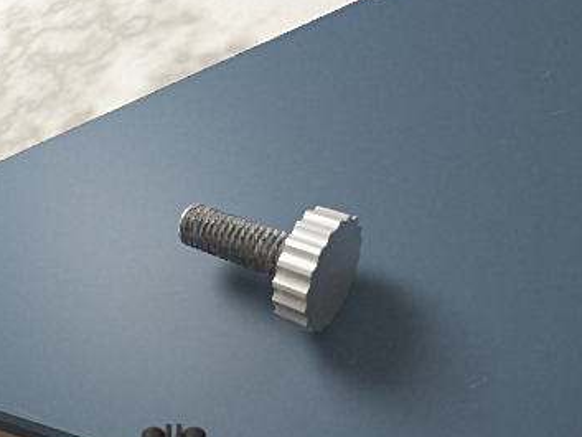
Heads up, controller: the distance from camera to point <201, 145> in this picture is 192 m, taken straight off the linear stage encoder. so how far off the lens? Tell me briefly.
192 m can't be right. It looks like about 192 millimetres.
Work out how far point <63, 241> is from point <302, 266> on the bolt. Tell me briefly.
94 millimetres
